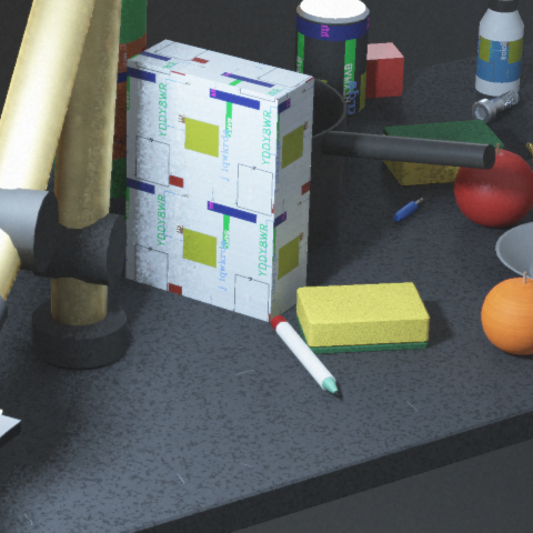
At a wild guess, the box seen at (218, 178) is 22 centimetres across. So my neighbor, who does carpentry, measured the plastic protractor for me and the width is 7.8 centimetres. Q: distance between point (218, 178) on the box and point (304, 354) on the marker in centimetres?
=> ~17 centimetres
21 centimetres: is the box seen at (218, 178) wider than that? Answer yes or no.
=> no
